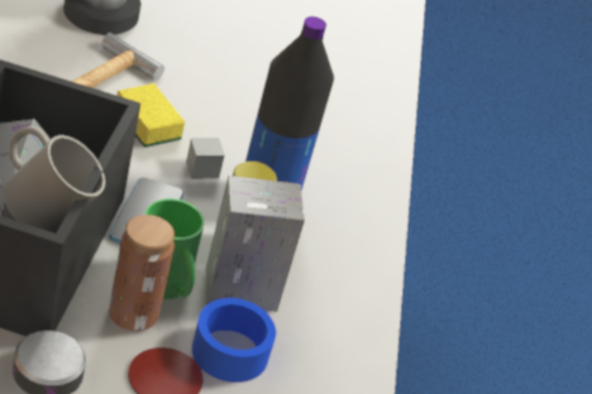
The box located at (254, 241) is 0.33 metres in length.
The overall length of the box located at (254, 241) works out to 0.33 metres.
